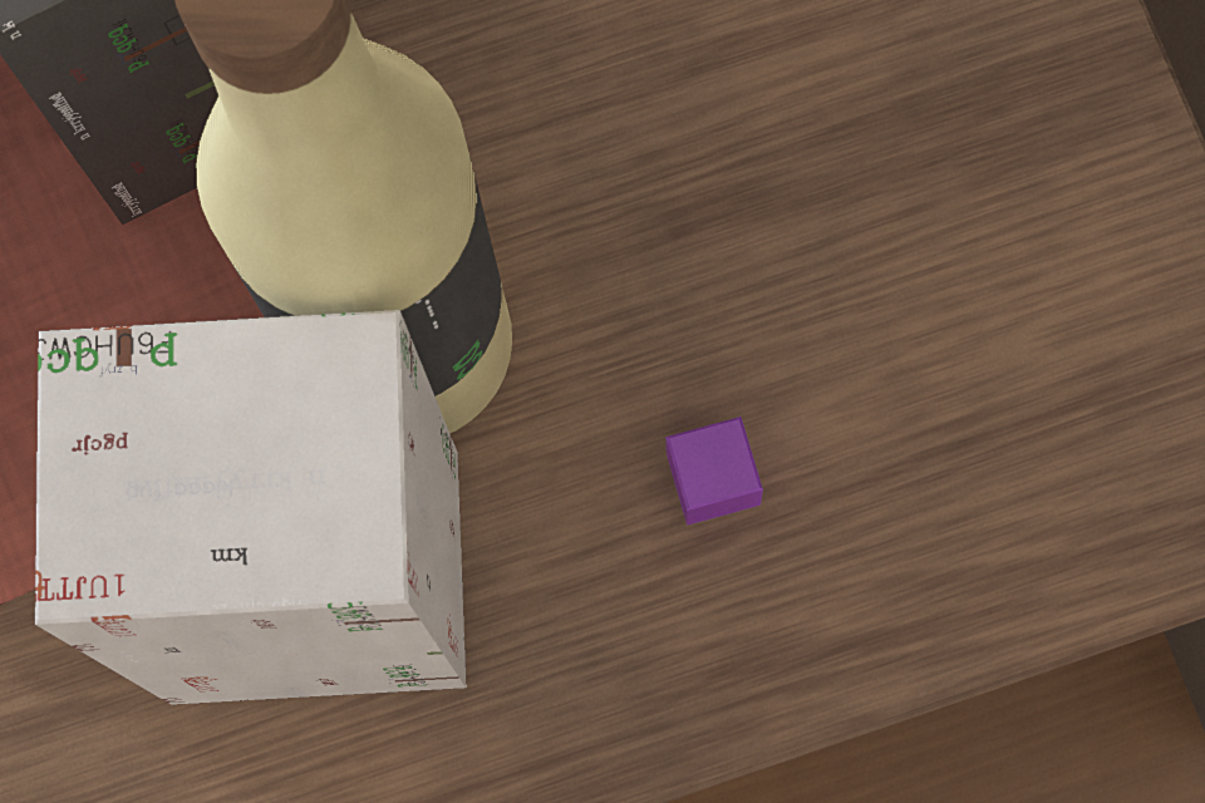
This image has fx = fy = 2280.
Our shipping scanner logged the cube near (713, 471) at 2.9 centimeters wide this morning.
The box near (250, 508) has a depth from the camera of 64.2 centimeters.
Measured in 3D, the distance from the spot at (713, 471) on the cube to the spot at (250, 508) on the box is 20.7 centimeters.
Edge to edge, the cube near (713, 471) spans 2.9 centimeters.
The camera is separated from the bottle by 61.8 centimeters.
